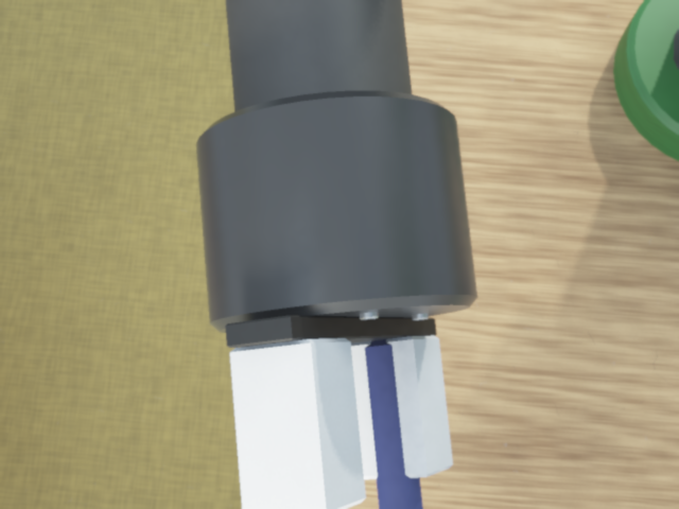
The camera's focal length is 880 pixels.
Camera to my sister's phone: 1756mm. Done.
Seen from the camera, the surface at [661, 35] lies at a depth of 550mm.
